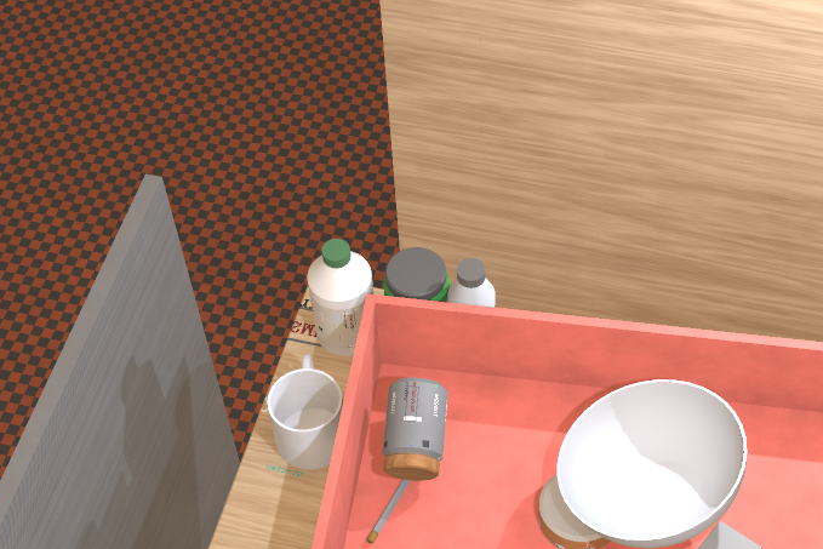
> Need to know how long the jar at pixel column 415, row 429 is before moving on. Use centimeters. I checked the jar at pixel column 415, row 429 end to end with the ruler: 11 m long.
Roughly 11 centimeters. The 11 m figure must have the wrong number or unit.
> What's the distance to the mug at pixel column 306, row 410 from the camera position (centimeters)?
169 centimeters
